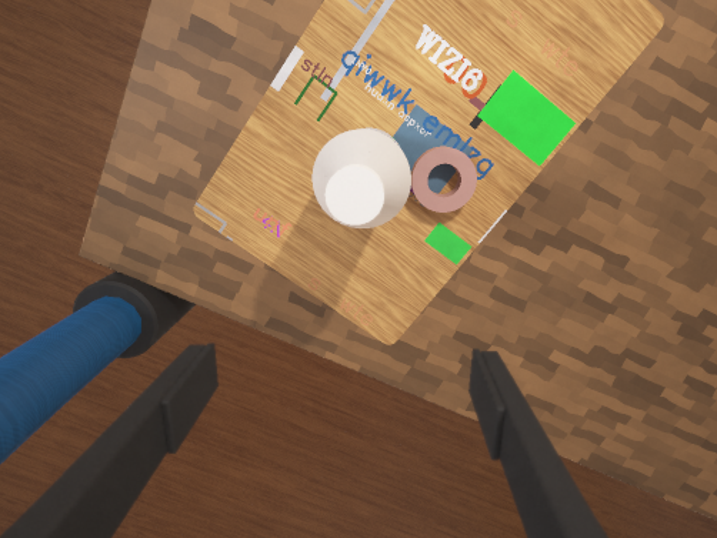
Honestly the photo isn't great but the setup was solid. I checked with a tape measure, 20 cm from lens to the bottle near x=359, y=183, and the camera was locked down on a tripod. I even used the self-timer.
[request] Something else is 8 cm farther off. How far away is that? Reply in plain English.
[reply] It works out to 28 cm.
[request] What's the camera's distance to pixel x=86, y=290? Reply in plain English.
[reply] The depth is 43.3 cm.
